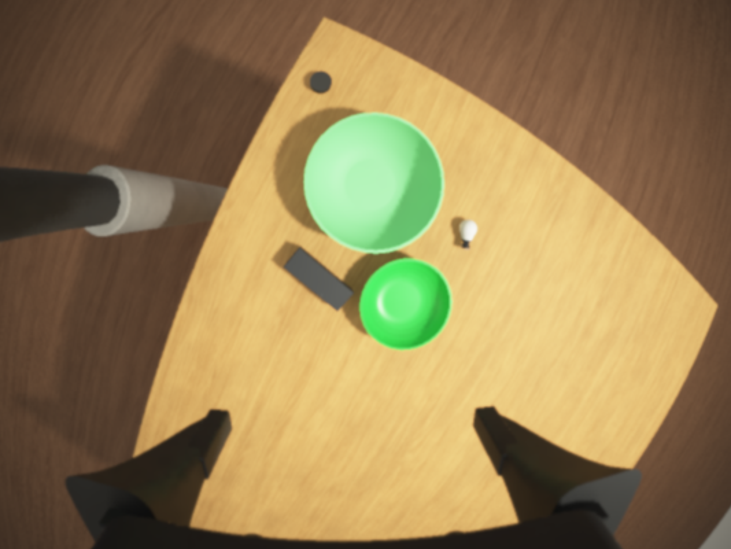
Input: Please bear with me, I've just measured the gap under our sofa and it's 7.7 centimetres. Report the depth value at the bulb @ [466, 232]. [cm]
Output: I'd estimate 44.6 centimetres.
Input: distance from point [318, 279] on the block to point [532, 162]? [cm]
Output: My estimate is 32.2 centimetres.
